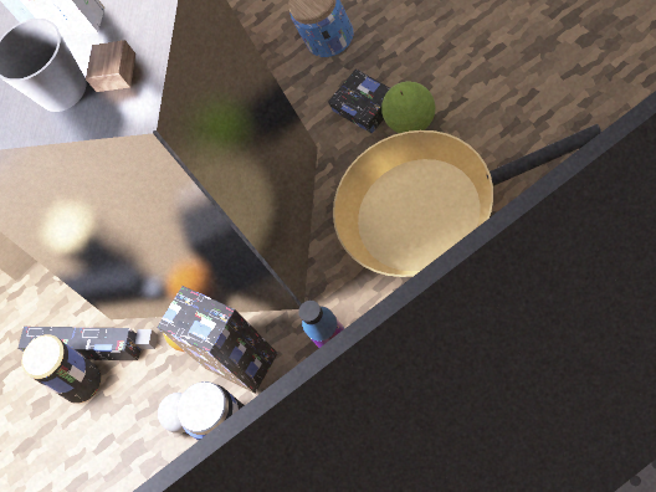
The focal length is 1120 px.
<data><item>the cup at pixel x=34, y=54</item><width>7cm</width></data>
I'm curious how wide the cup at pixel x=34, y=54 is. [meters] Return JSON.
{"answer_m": 0.07}
